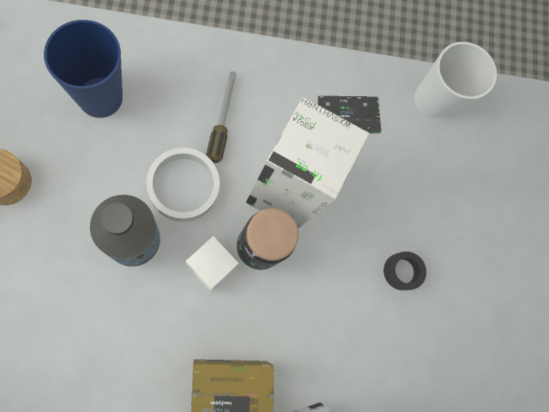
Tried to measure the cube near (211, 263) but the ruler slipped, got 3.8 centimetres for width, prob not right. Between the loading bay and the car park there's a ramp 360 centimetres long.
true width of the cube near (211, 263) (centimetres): 4.5
